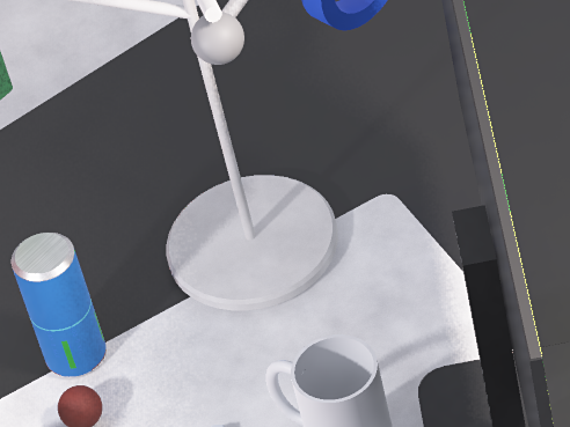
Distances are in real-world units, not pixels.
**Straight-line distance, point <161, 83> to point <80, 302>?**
1 foot

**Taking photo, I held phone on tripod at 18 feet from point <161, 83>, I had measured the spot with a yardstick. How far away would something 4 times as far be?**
72 feet

